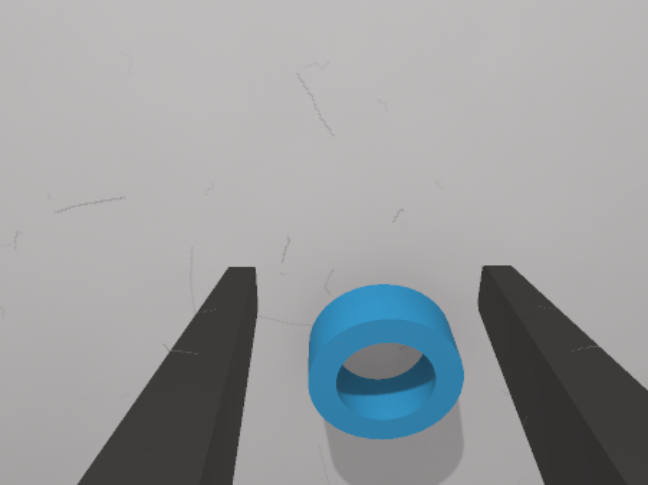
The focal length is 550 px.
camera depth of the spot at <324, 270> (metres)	0.18
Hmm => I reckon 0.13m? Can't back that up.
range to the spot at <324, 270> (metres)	0.18
